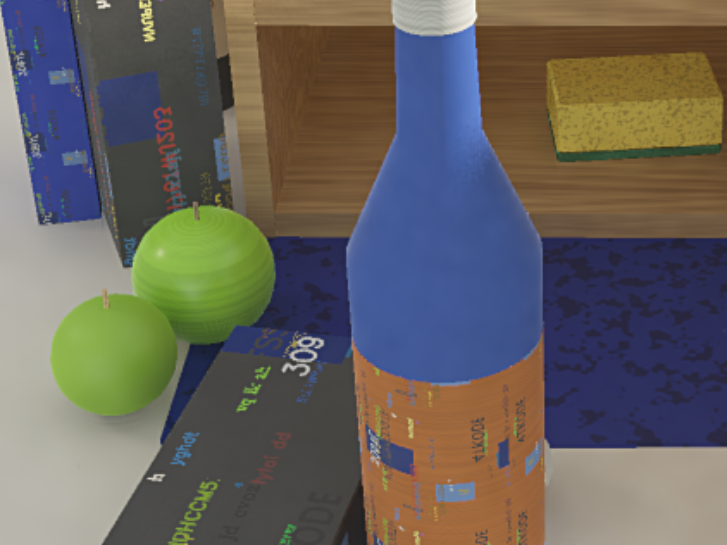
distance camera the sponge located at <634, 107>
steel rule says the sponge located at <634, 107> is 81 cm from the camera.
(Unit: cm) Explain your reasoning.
Depth = 81.0 cm, as given
Answer: 81.0 cm
